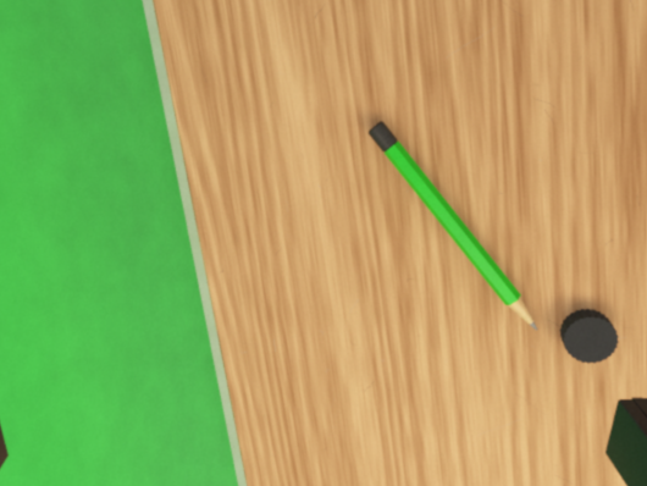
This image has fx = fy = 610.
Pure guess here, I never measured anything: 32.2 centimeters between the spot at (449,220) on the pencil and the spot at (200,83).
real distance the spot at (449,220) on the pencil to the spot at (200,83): 16.7 centimeters
